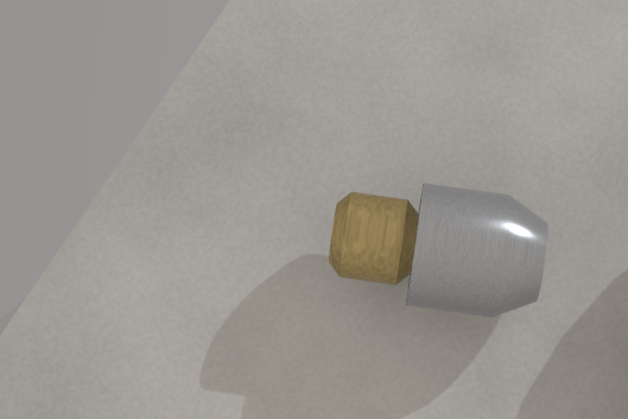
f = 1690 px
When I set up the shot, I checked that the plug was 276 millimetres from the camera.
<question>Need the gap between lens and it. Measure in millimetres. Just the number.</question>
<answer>276</answer>
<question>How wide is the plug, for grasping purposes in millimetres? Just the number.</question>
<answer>20</answer>
